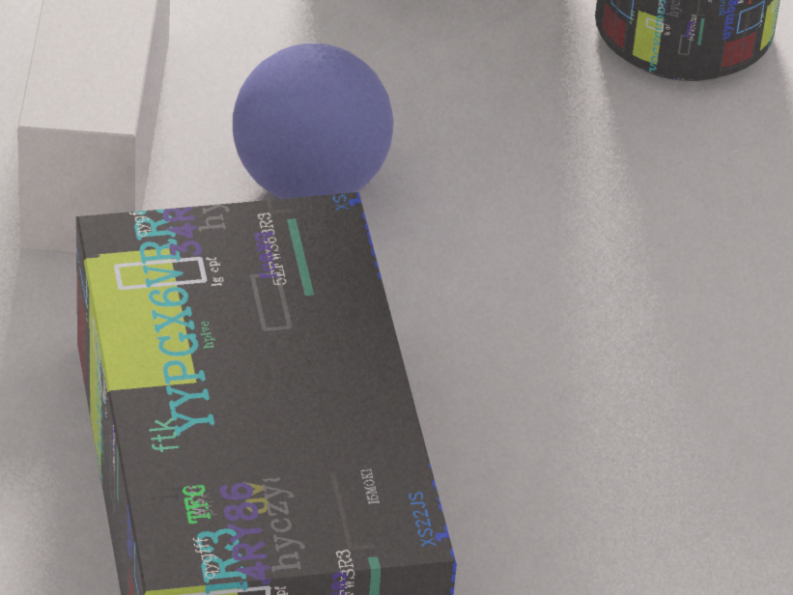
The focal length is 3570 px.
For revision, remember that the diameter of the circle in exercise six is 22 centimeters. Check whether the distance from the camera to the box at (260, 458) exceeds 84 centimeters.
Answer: yes
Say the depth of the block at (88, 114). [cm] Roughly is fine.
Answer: 121 centimeters
